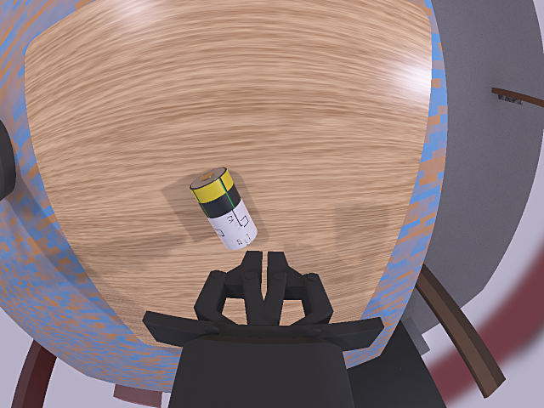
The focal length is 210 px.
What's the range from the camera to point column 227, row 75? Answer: 0.11 m.
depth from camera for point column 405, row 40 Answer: 0.1 m, roughly.
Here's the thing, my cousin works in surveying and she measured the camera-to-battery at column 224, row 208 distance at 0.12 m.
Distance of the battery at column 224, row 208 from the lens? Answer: 0.12 m.
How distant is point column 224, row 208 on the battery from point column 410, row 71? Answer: Straight line: 0.17 m.
